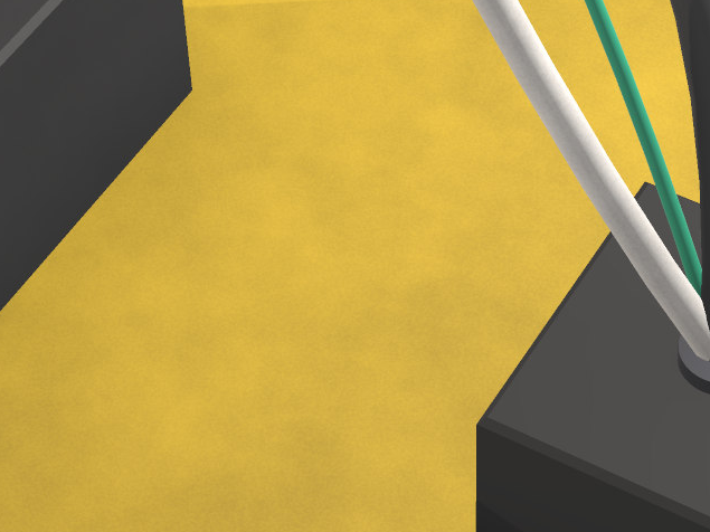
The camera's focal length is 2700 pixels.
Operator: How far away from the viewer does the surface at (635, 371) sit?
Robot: 0.678 m.
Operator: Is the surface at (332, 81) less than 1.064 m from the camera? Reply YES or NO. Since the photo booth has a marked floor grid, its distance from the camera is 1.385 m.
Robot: NO.
